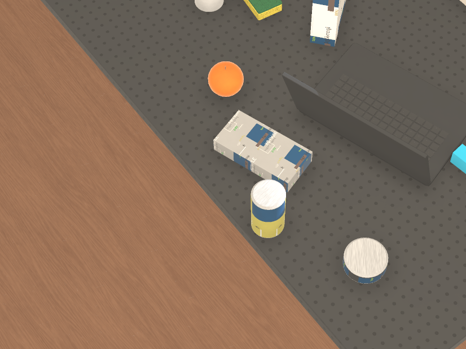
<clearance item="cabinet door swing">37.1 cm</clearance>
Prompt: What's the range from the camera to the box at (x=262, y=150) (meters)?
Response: About 2.11 m

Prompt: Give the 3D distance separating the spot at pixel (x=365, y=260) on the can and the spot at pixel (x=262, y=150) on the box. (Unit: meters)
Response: About 0.31 m

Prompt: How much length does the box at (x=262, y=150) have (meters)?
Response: About 0.19 m

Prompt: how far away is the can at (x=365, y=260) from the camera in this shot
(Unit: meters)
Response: About 1.98 m

